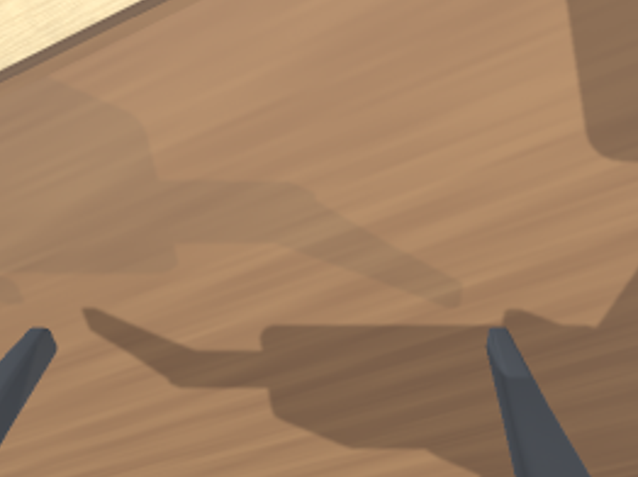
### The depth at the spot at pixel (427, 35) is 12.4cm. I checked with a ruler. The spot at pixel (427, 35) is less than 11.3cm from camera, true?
no

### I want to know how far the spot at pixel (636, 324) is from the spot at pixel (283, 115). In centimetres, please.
~12.5cm

